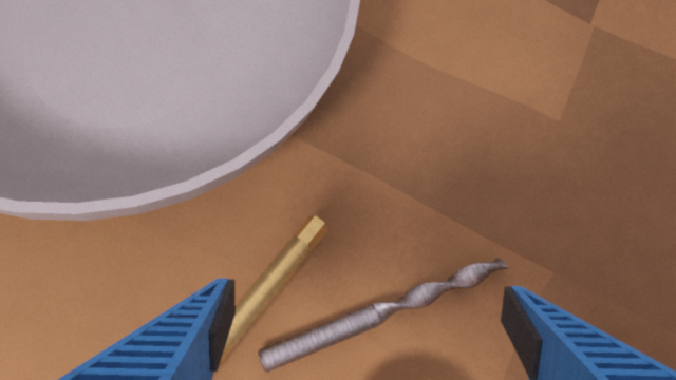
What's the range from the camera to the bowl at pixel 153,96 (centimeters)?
approx. 22.3 cm

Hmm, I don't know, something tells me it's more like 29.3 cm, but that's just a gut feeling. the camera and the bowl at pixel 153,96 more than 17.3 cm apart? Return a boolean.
true

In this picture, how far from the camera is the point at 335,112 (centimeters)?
approx. 23.5 cm

